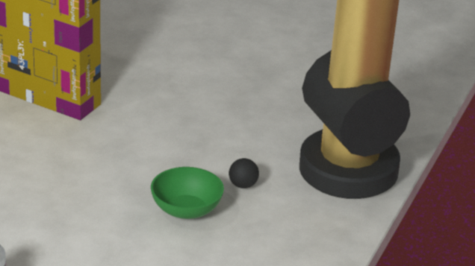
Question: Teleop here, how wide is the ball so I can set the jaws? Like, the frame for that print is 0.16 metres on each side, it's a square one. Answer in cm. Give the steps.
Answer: Distance from the camera ≈ 214.9 cm
Edges: (228, 173), (258, 173)
Span in the image = 258 − 228 = 30 px
Focal length ≈ 1550 px
Actual span = distance from the camera × span in the image / focal length = 214.9 × 30 / 1550 = 4.2 cm
